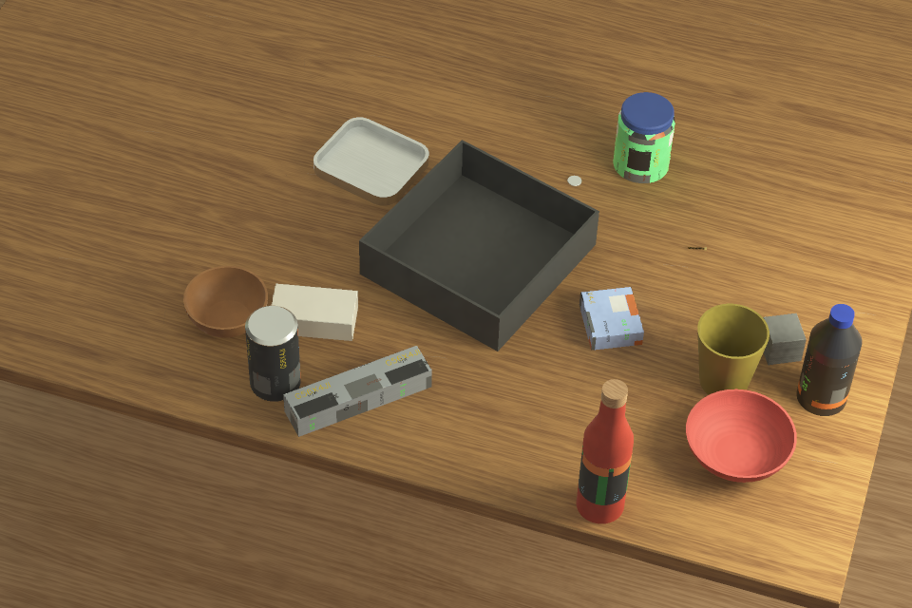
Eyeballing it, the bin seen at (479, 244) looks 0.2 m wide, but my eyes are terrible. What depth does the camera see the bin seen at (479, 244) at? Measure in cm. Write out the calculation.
Real size ≈ 24.5 cm
Endpoints: (402, 199), (557, 286)
Size in pixels = √((557 - 402)² + (286 - 199)²) = 178 px
Focal length ≈ 2090 px
Depth = focal length · real size / size in pixels = 2090 · 24.5 / 178 = 287.7 cm
